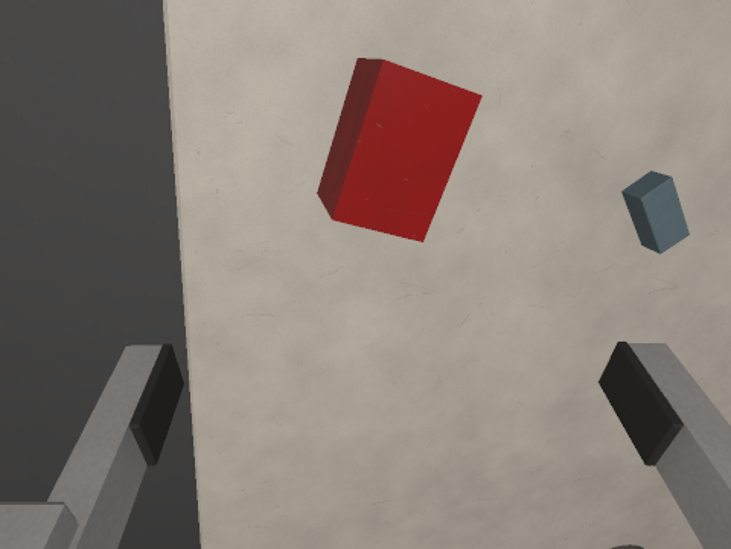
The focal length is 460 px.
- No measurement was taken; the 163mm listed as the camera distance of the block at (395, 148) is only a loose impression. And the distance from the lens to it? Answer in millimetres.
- It's 190mm away.
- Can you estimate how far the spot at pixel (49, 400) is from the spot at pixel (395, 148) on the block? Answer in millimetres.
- Just about 1285mm.
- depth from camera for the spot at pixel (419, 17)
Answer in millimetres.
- Looks like 211mm.
